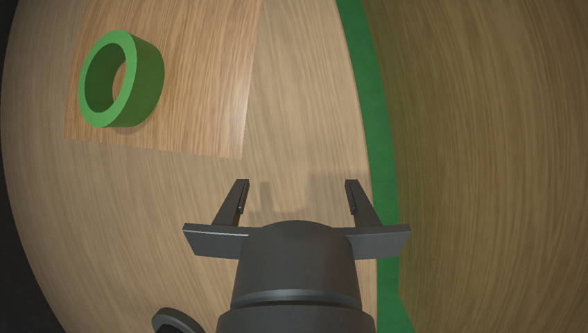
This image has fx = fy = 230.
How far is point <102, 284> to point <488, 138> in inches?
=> 28.8 inches
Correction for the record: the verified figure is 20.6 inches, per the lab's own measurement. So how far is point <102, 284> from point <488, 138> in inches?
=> 20.6 inches
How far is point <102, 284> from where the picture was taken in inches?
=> 7.8 inches
